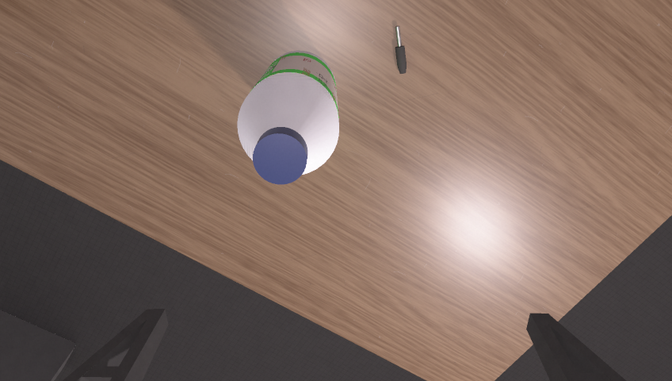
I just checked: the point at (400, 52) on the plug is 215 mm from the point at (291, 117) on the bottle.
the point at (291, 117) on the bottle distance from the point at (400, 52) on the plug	215 mm
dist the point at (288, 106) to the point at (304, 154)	49 mm
